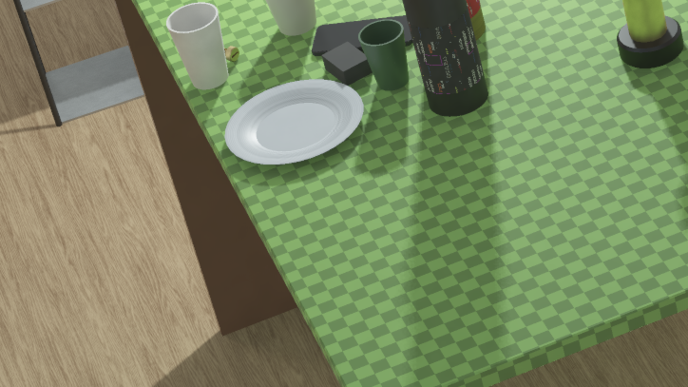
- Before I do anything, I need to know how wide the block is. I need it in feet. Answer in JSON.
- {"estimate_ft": 0.2}
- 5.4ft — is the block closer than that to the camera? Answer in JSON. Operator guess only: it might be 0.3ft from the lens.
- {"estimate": false}
